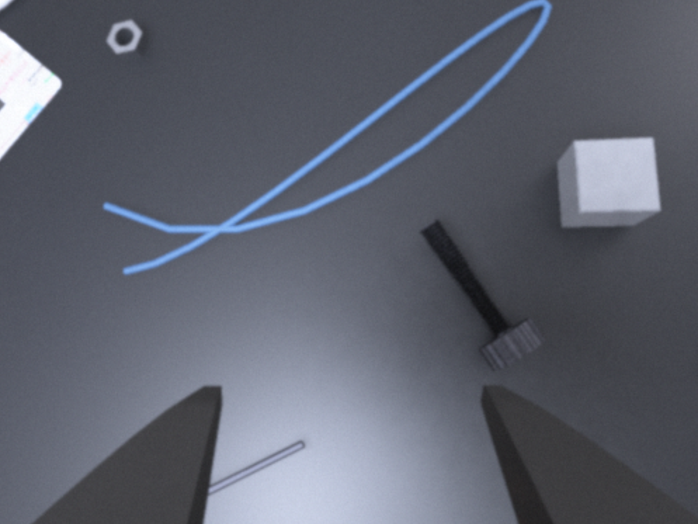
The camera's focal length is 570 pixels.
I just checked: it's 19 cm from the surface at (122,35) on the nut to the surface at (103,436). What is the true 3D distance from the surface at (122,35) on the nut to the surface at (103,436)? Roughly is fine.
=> 19 cm
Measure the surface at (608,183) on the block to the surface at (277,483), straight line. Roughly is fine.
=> 18 cm
